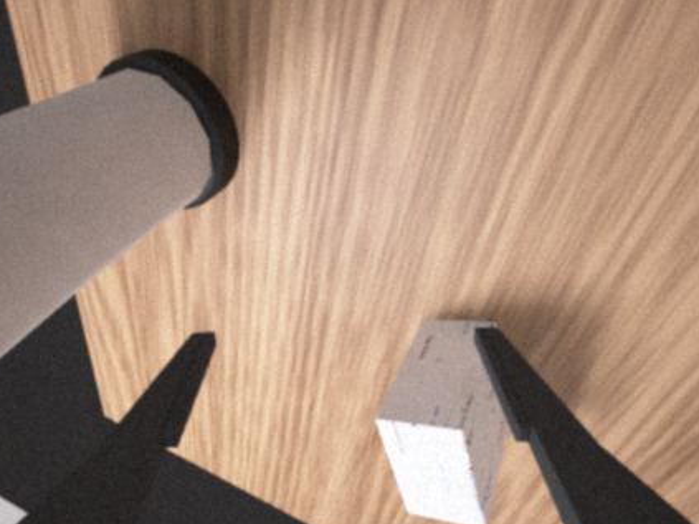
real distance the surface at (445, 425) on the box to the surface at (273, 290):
16.1 cm
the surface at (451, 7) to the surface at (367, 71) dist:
4.7 cm
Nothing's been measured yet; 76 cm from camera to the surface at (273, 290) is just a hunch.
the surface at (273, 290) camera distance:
35.5 cm
